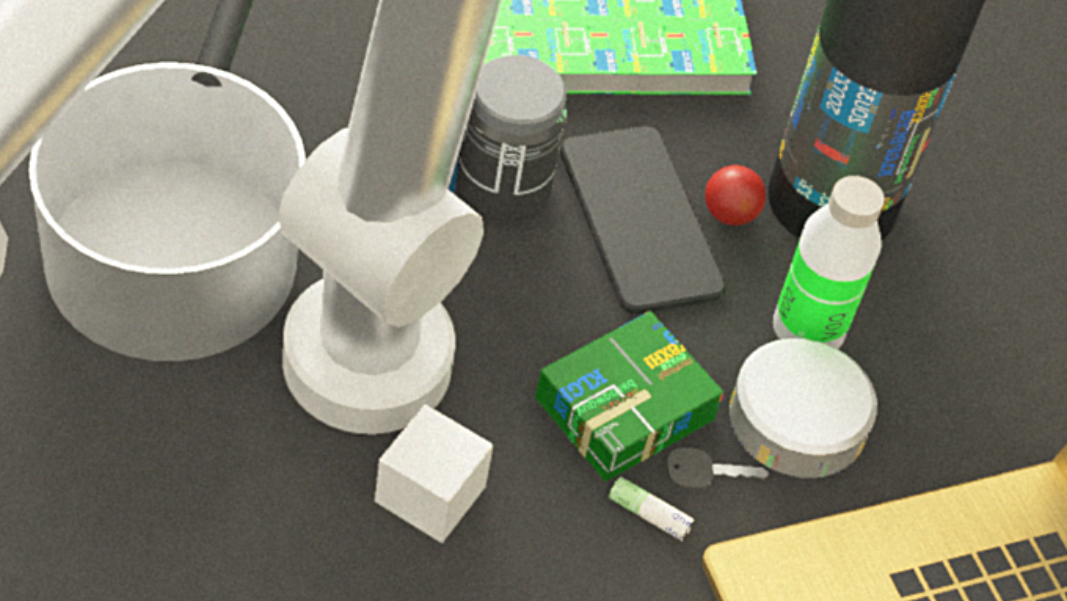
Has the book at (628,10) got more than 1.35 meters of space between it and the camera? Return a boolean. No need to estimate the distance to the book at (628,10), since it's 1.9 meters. True.
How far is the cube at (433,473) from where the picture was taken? About 1.54 meters.
